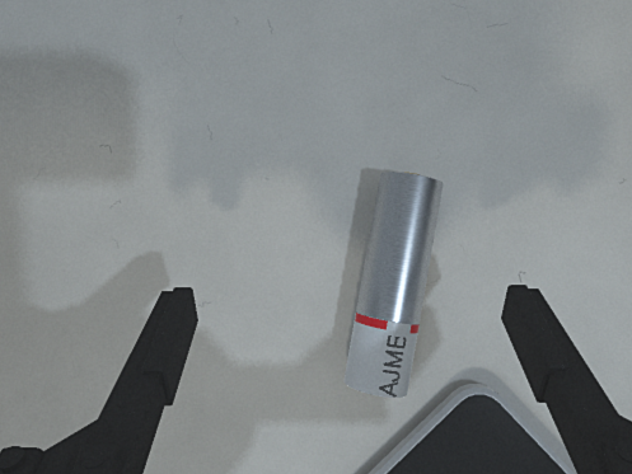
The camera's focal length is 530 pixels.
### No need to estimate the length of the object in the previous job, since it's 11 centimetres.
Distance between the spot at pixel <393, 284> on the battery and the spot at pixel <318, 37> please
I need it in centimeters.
Just about 9.2 centimeters.

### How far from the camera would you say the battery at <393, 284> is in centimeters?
16.4 centimeters or so.

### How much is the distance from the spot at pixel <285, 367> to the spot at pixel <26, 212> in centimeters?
About 10.7 centimeters apart.

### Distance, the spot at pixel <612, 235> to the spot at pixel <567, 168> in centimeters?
~2.8 centimeters

